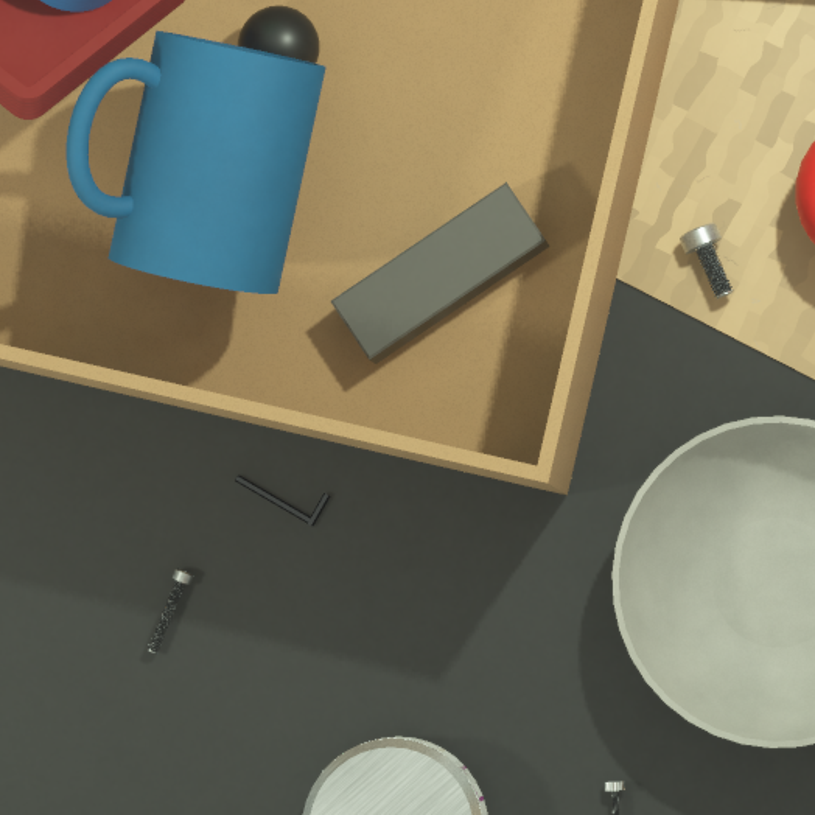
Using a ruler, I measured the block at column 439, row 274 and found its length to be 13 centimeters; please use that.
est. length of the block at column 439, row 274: 13 centimeters
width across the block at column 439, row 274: 5 centimeters
